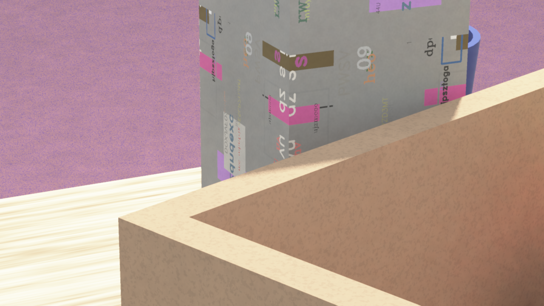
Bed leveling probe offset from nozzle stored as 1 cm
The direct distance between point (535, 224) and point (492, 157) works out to 4.3 cm.
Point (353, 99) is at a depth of 46 cm.
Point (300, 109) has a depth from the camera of 45.3 cm.
